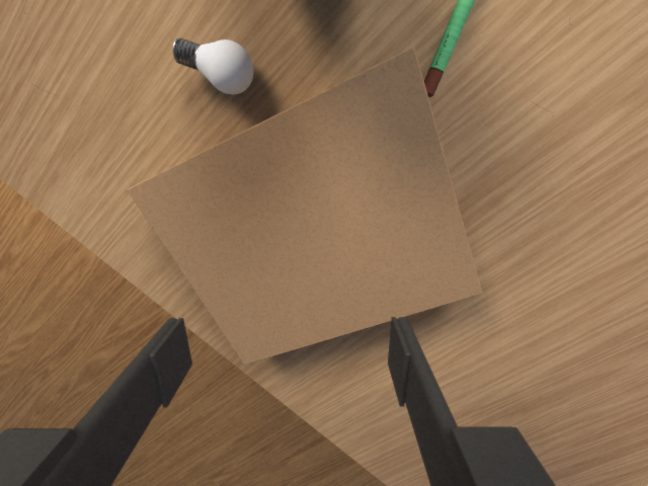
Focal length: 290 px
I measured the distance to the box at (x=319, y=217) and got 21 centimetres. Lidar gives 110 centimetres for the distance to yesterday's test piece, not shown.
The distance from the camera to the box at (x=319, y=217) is 21 centimetres.
